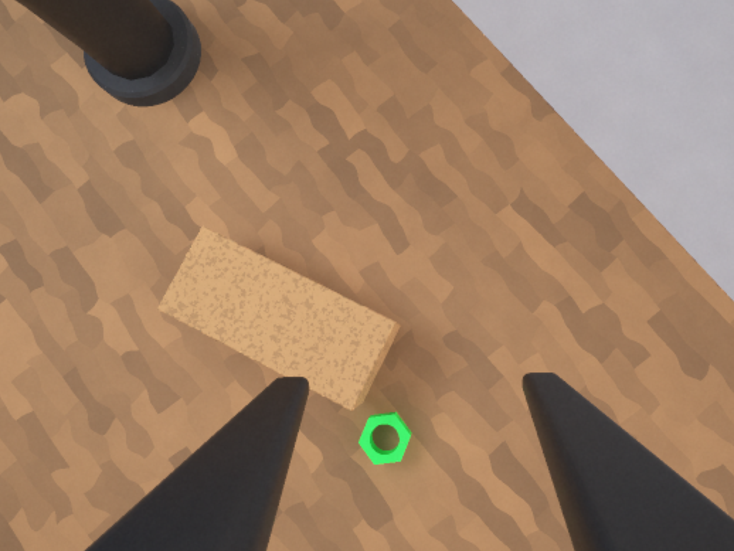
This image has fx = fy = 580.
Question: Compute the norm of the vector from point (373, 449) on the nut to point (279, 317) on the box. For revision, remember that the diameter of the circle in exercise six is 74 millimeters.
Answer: approximately 115 millimeters

